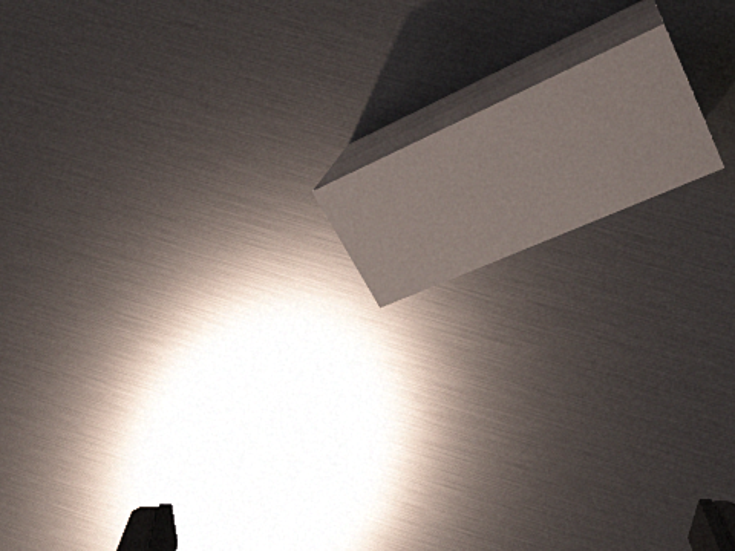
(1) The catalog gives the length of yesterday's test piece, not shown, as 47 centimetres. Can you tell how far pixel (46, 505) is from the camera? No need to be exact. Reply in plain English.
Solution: About 29 centimetres.
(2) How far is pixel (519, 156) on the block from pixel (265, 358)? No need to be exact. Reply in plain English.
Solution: Roughly 10 centimetres.
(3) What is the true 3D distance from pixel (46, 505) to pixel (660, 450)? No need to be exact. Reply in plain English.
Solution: Estimated: 19 centimetres.
